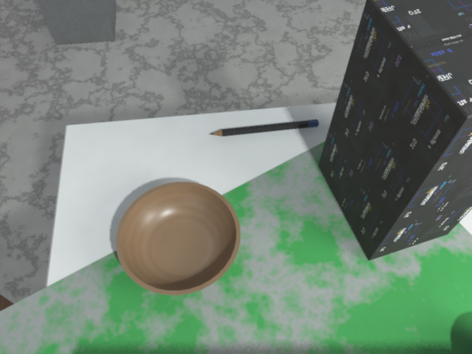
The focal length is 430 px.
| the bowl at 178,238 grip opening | 8.6 cm. |
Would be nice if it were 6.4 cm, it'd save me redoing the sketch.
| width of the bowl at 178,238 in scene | 8.6 cm. |
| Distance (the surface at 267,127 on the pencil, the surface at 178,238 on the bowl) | 12.7 cm. |
